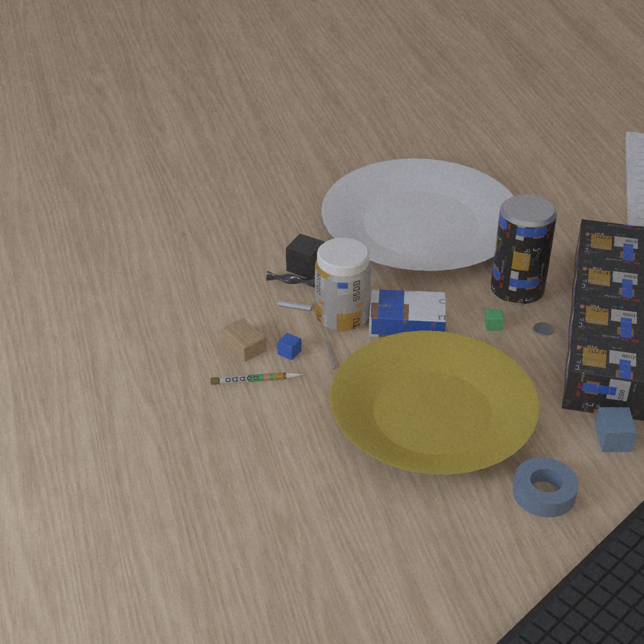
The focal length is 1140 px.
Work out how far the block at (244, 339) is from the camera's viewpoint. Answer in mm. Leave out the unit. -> 1295
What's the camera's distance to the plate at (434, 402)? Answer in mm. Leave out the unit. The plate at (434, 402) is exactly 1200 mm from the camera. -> 1200
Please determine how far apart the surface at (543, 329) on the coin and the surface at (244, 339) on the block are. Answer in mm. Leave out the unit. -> 341
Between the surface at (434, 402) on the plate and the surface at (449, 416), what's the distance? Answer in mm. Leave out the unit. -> 26
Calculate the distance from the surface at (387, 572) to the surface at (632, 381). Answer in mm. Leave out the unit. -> 329
